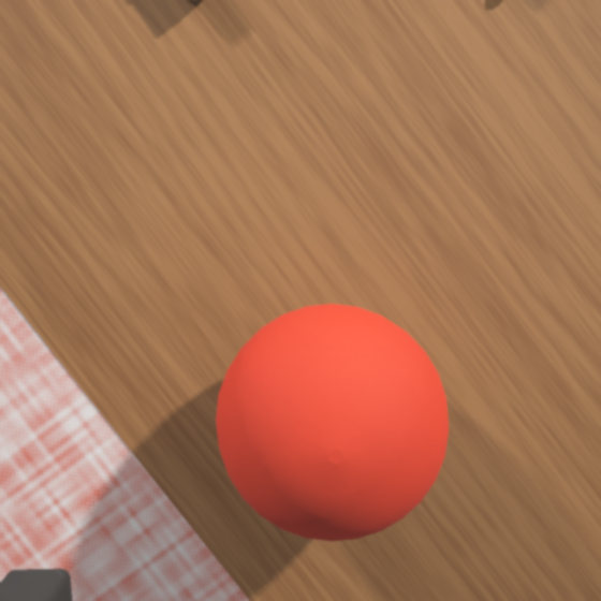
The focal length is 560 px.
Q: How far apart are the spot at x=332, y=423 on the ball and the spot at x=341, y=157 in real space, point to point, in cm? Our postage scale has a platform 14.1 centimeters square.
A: 8.5 centimetres.
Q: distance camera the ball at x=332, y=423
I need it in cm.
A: 11.2 centimetres.
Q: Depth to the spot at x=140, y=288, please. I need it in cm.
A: 16.8 centimetres.
